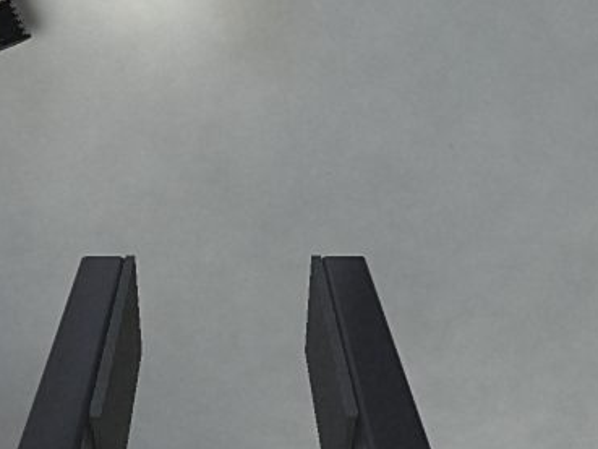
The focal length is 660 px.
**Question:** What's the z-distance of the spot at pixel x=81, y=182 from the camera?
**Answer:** Around 0.443 m

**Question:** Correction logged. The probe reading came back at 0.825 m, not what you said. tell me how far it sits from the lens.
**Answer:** 0.825 m

